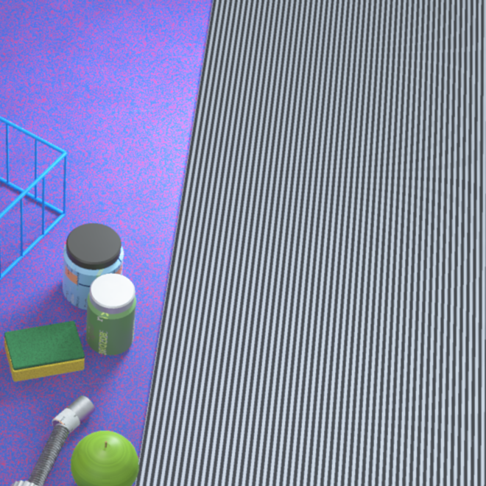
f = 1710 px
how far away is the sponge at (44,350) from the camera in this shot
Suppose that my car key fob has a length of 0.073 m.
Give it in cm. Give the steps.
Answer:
True size ≈ 9.3 cm
Endpoints: (7, 357), (81, 344)
Apparent size = √((81 − 7)² + (357 − 344)²) = 75 px
Depth = focal length × true size / apparent size = 1710 × 9.3 / 75 = 212.0 cm
